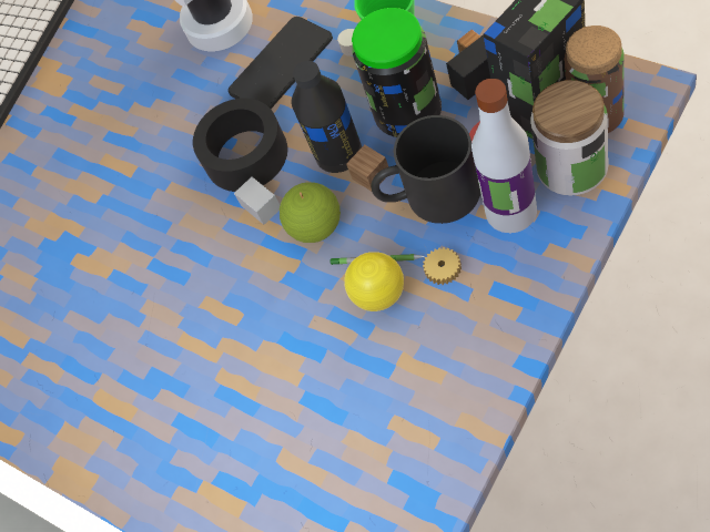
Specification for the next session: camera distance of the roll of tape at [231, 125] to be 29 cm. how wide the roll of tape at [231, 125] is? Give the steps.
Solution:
Depth ≈ 132.9 cm
Edge pixels: (201, 165), (279, 125)
Apparent size = √((279 − 201)² + (165 − 125)²) = 88 px
Focal length ≈ 1070 px
True size = depth × apparent size / focal length = 132.9 × 88 / 1070 = 10.9 cm
